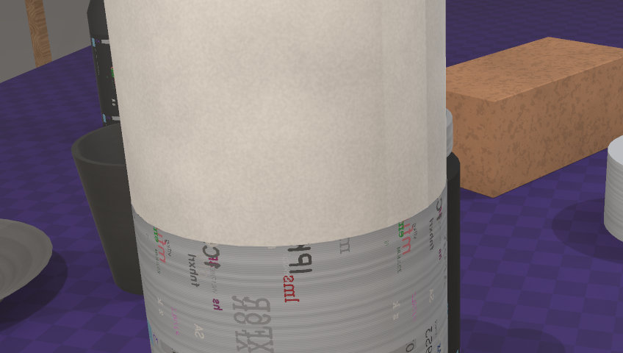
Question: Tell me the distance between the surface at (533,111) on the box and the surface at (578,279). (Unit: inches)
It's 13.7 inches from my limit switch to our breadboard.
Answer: ~6.2 inches

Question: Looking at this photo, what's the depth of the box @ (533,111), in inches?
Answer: ~25.3 inches

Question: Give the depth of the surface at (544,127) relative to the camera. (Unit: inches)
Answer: ~25.9 inches

